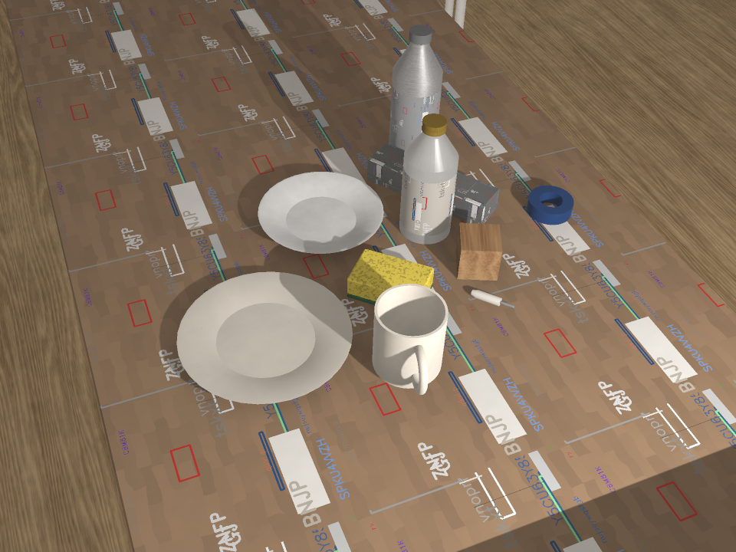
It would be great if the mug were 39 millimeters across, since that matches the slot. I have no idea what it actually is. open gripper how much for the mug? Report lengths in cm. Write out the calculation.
Depth ≈ 93.3 cm
Edges: (373, 333), (444, 342)
Size in pixels = √((444 - 373)² + (342 - 333)²) = 72 px
Focal length ≈ 860 px
Actual size = depth × size in pixels / focal length = 93.3 × 72 / 860 = 7.8 cm
